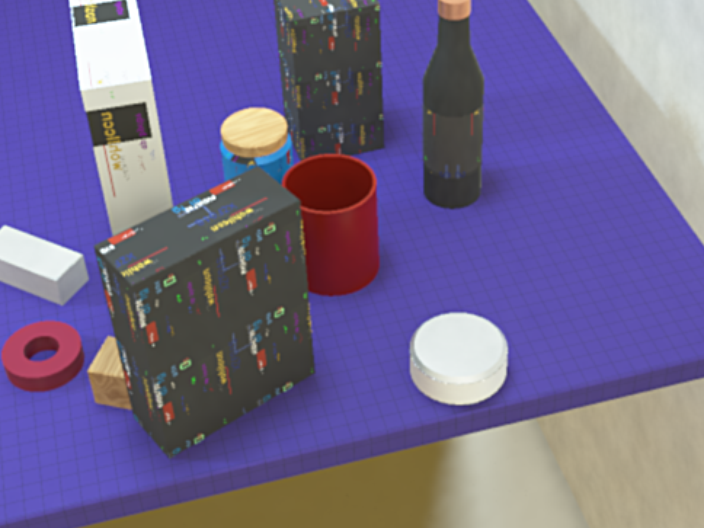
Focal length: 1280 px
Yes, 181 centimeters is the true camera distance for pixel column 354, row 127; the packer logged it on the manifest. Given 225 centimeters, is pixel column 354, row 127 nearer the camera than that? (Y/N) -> Y
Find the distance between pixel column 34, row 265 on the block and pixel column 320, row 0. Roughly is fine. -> 51 centimeters
